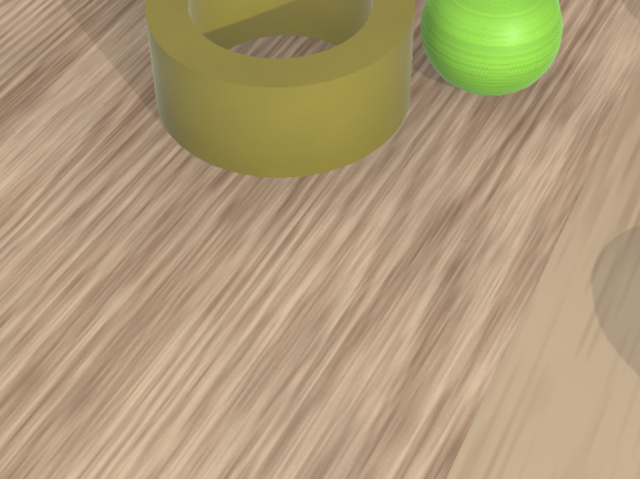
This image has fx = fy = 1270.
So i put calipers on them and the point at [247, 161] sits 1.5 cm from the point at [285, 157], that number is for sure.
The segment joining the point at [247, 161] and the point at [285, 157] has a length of 1.5 cm.
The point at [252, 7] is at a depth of 52.6 cm.
